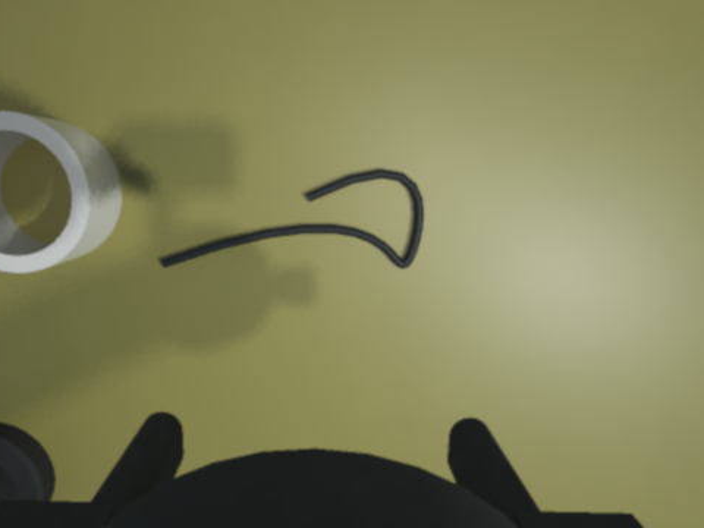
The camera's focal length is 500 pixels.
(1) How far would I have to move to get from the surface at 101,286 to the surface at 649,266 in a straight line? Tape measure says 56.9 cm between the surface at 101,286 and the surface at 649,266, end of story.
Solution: From what you told me, 56.9 cm.
